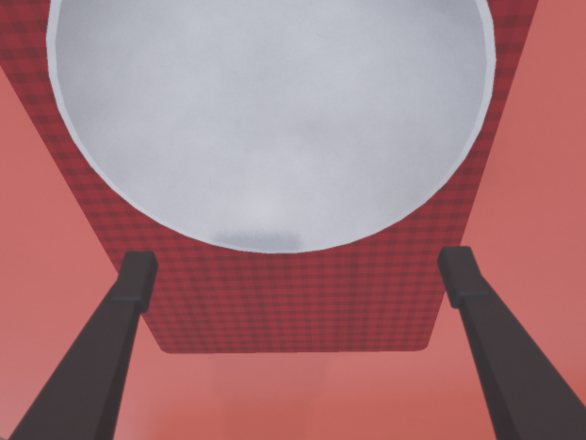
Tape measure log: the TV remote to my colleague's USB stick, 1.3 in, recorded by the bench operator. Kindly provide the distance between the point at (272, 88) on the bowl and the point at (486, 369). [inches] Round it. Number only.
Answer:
6
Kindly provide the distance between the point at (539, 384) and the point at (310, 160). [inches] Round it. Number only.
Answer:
6
